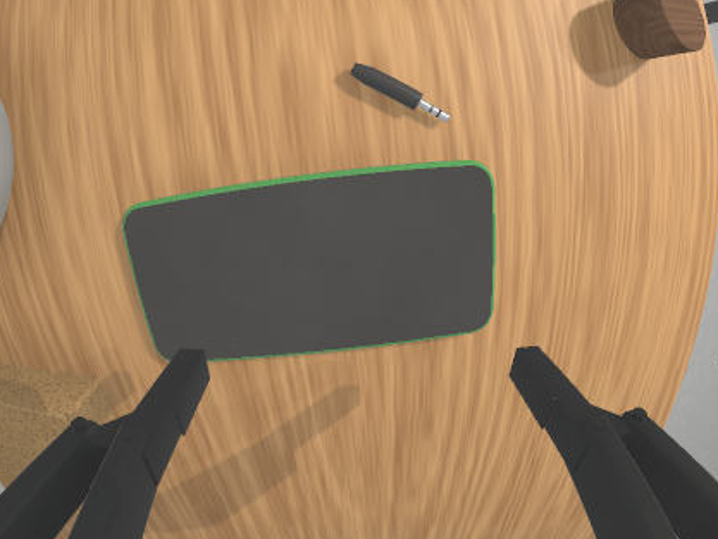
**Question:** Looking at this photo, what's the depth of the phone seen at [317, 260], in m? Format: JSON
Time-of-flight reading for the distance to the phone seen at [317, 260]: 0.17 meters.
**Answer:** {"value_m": 0.17}

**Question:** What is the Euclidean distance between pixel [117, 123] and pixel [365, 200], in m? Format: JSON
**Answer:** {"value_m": 0.13}

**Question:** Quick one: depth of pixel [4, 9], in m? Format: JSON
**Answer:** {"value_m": 0.112}

